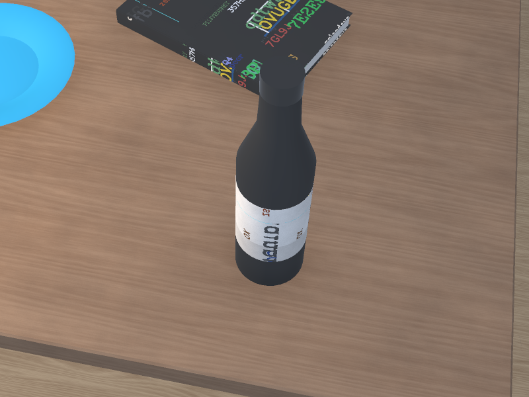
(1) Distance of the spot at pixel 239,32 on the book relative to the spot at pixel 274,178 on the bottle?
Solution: Around 12.4 inches.
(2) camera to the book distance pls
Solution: Around 34.5 inches.
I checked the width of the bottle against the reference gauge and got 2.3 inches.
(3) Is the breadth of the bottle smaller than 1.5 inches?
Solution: Nope.
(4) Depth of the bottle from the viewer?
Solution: Around 24.1 inches.
